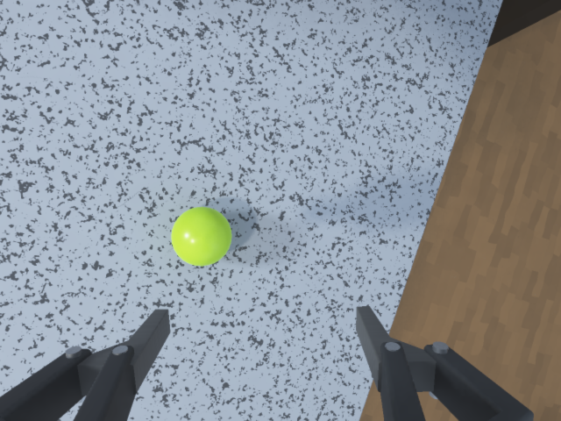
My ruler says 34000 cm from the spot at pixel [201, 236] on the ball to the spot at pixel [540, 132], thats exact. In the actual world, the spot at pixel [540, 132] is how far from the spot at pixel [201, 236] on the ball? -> I think there's been a mix-up: it looks like 163.4 cm, not 34000 cm.
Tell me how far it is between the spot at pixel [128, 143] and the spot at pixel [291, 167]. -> Roughly 12.7 cm.
